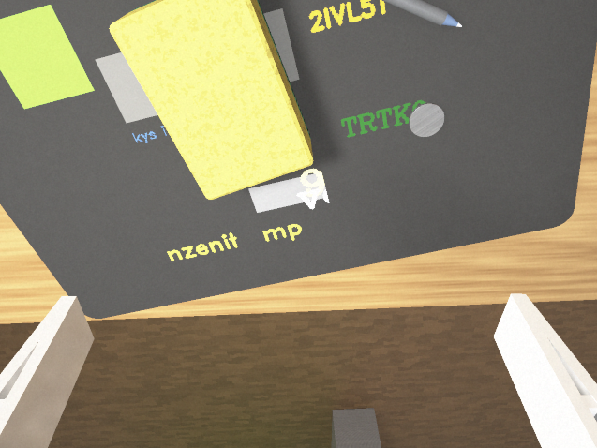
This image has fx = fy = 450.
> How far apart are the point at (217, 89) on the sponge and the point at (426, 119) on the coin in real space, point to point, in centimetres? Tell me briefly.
12.4 cm
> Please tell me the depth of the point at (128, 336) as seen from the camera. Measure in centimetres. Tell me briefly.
Its depth is about 132.9 cm.
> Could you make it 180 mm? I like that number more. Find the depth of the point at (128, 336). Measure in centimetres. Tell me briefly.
I'd say 132.9 cm.
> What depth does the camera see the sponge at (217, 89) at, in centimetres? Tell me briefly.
Somewhere near 21.6 cm.
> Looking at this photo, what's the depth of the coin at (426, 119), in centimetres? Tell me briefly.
I'd estimate 26.4 cm.
